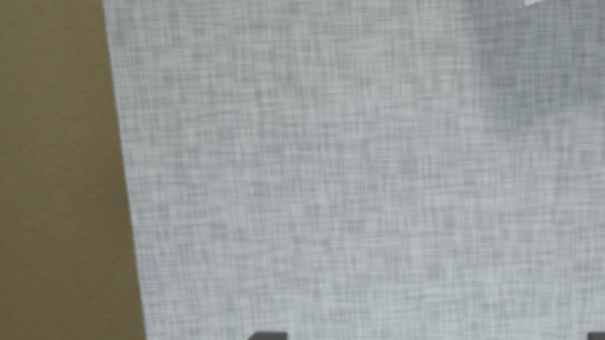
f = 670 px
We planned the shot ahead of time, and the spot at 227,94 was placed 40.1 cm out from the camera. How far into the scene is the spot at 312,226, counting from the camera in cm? 40.8 cm
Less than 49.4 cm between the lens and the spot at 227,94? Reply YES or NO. YES
